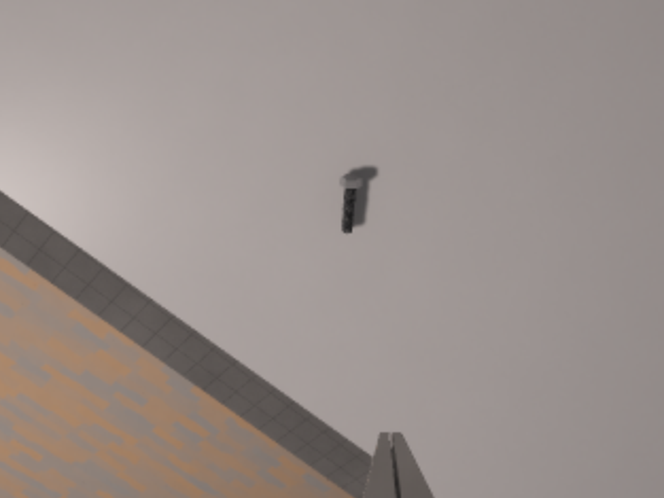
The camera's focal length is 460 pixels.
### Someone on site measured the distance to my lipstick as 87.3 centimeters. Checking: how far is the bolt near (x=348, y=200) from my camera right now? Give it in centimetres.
22.7 centimeters.

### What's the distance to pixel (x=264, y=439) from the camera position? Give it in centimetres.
154.2 centimeters.

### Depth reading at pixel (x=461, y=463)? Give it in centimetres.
31.4 centimeters.

